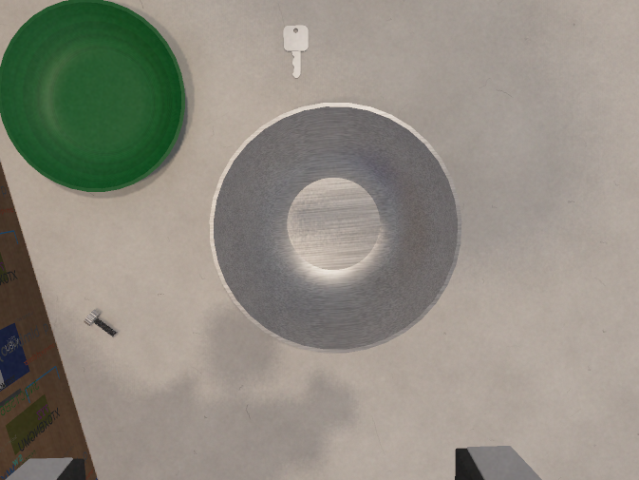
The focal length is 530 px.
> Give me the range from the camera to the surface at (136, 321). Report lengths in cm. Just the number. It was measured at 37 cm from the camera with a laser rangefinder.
37
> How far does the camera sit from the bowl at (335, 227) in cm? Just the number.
35.8
